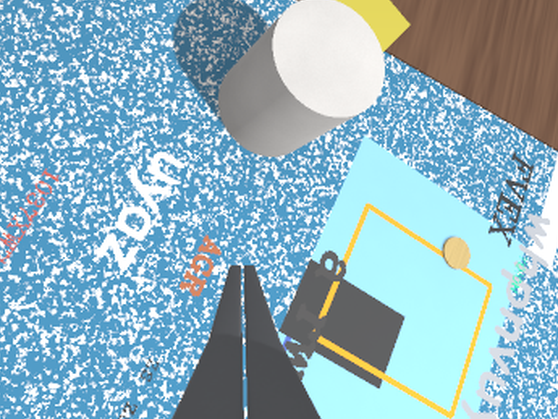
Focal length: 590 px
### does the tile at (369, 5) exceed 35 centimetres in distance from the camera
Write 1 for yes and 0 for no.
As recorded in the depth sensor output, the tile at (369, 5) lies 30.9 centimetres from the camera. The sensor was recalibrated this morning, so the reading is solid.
0

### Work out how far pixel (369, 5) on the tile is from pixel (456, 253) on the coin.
13.5 centimetres

